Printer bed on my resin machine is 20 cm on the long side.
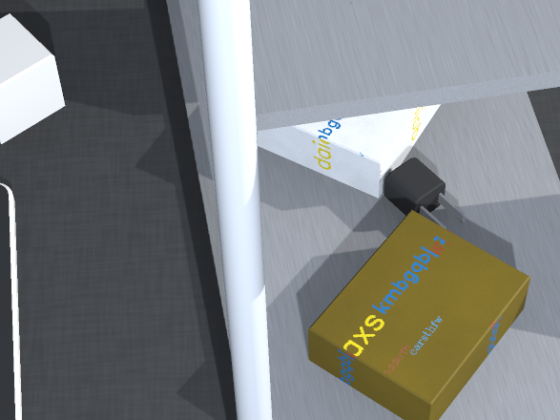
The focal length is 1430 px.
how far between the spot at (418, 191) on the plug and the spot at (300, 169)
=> 6.8 cm
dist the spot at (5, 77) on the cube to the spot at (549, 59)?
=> 38.8 cm
